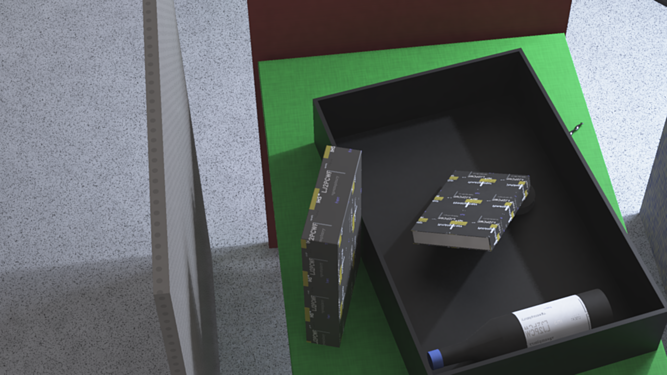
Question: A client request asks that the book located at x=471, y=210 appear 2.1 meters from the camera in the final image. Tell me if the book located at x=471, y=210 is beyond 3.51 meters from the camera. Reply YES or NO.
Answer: NO.

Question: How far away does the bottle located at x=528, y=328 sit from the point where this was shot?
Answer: 2.07 meters.

